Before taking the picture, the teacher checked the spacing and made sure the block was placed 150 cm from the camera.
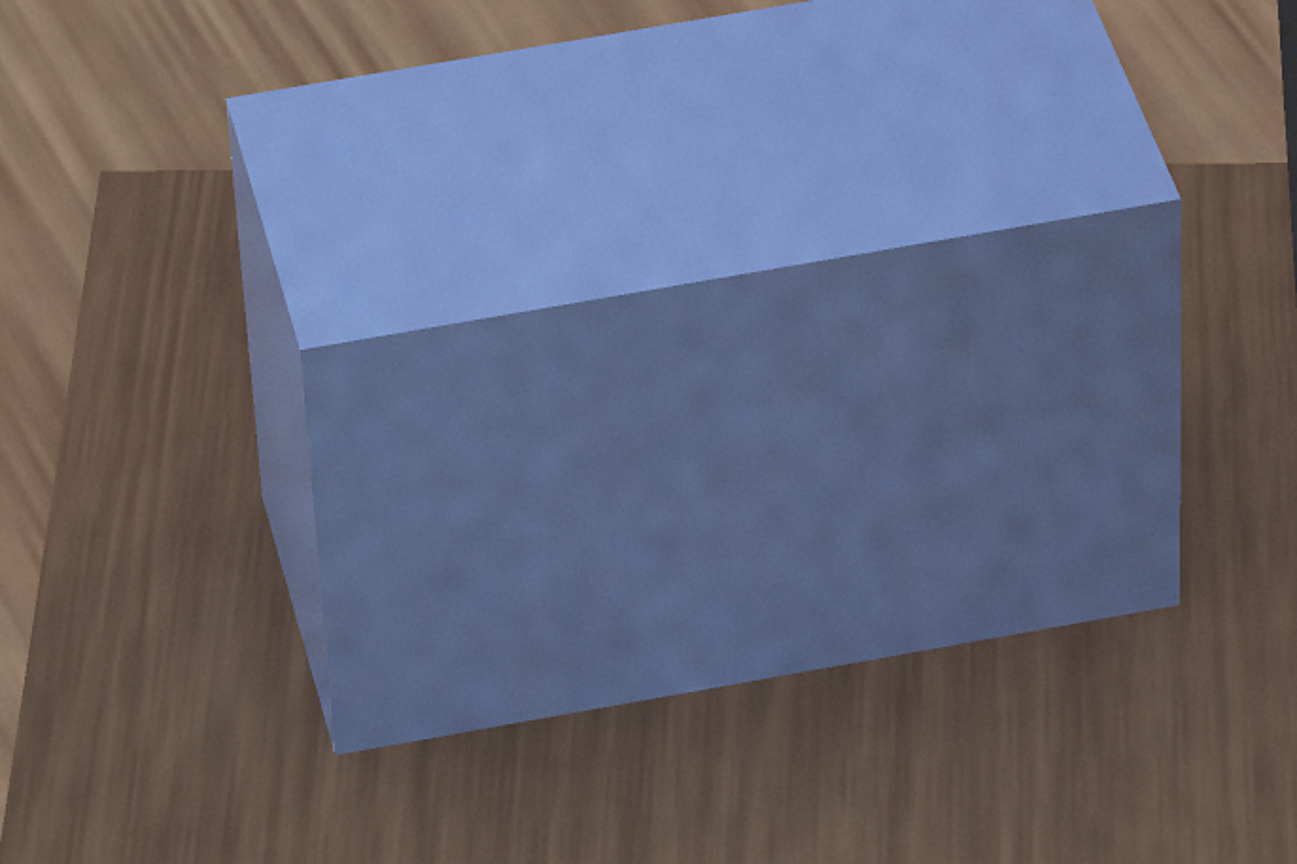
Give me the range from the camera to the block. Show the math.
Depth ≈ 150.0 cm (from the question)
So the depth is 150.0 cm.
